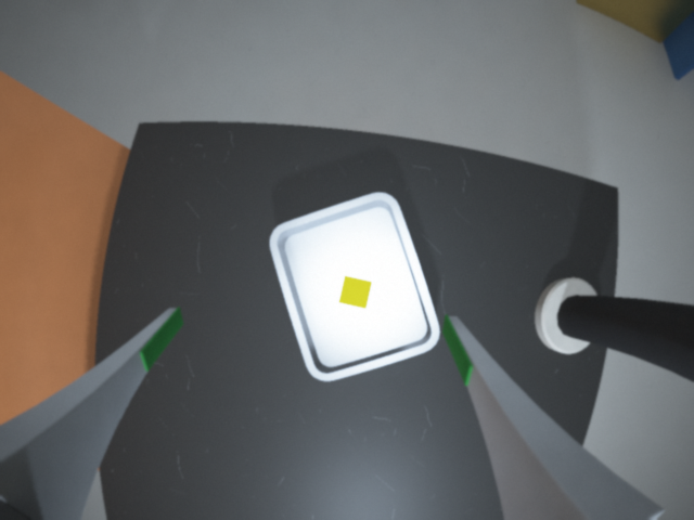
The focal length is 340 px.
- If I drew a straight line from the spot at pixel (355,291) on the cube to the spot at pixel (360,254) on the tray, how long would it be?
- 5.1 centimeters or so.
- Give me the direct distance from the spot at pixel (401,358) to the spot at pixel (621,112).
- It comes to 141.7 centimeters.
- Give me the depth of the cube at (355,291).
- Looks like 34.6 centimeters.
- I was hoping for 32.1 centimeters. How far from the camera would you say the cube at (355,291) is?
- About 34.6 centimeters.
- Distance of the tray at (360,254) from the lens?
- I'd say 37.9 centimeters.
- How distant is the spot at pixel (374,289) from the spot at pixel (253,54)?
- It's about 116 centimeters.
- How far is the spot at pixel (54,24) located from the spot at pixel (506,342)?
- Just about 290.2 centimeters.
